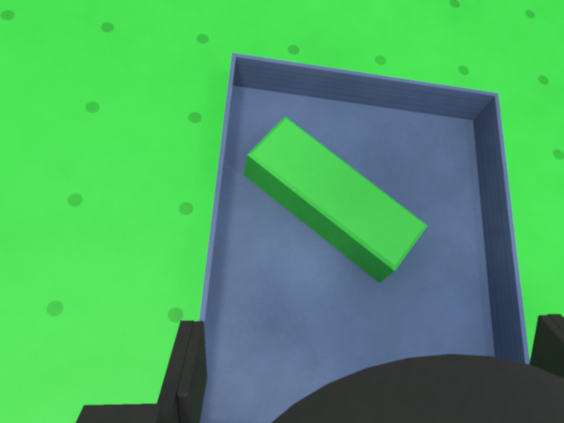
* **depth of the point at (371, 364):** 235 mm.
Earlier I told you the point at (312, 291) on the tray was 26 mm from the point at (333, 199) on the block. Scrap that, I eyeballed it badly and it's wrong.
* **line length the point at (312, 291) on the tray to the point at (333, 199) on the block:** 43 mm.
